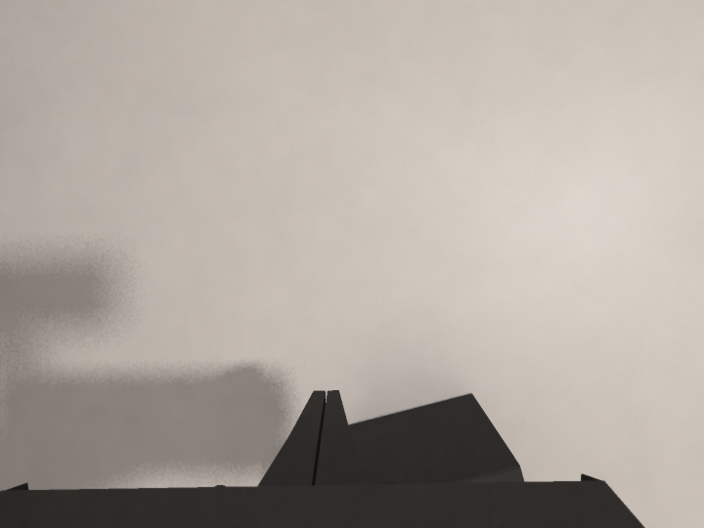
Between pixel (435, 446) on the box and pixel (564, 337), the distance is 9.5 centimetres.
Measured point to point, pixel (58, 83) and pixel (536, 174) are 25.8 centimetres apart.
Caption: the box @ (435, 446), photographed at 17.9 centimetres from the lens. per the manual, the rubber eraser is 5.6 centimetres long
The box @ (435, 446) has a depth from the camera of 17.9 centimetres.
